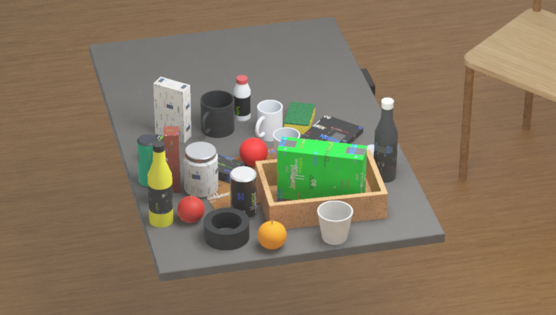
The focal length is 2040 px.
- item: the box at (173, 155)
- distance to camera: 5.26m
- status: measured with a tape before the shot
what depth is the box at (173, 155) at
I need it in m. 5.26
